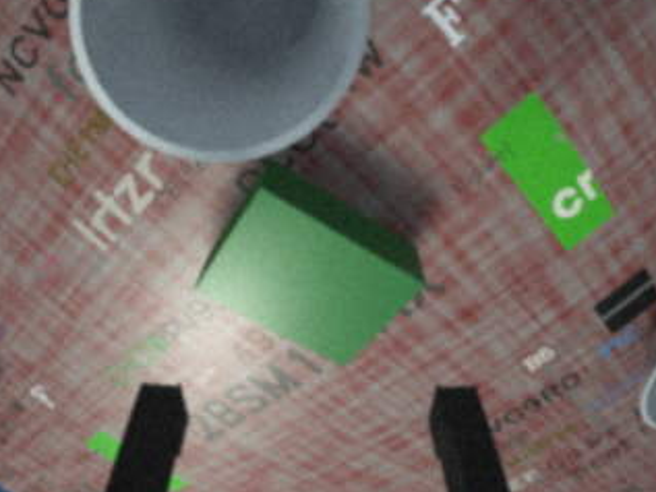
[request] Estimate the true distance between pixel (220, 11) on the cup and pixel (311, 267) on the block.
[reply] around 4.1 in
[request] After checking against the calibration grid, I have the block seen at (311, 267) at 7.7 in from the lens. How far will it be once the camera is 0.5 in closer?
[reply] 7.2 in
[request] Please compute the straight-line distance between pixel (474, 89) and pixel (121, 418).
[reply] around 11.4 in
